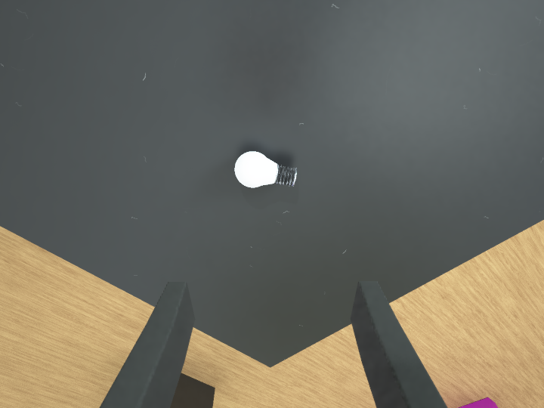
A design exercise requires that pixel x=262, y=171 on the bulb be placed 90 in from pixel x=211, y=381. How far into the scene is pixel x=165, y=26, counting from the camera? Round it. around 8 in
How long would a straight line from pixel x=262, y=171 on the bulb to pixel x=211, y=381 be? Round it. around 77 in
